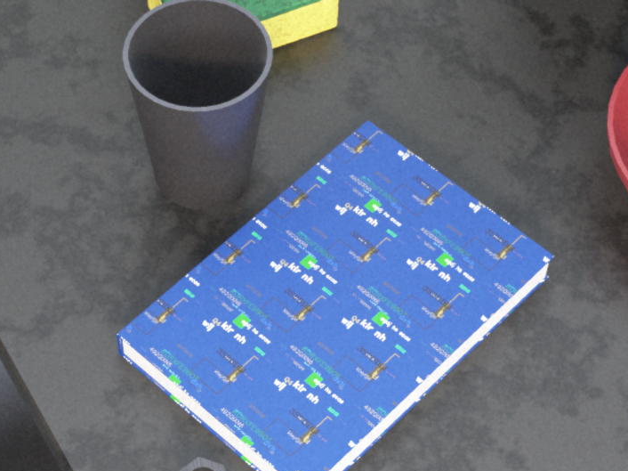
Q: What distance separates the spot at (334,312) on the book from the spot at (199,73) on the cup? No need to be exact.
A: Approximately 0.17 m.
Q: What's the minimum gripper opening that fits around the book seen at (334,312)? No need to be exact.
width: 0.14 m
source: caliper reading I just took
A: From what you told me, 0.14 m.
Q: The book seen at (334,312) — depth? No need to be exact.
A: It's 0.93 m away.
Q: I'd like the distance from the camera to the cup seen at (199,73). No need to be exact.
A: That's 0.98 m.
